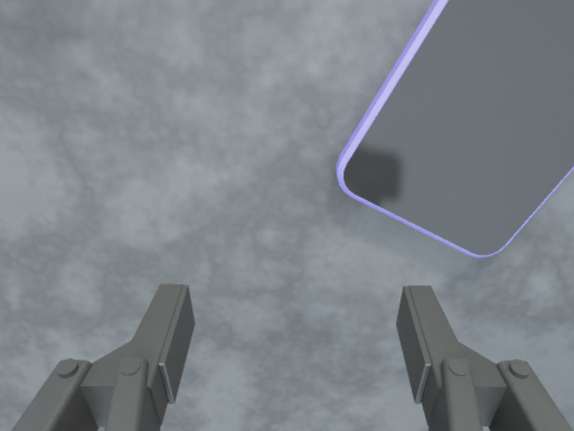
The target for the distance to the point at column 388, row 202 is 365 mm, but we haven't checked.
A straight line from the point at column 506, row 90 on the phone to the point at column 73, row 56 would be 144 mm long.
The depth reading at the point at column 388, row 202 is 163 mm.
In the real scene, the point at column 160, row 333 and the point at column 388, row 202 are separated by 92 mm, point to point.
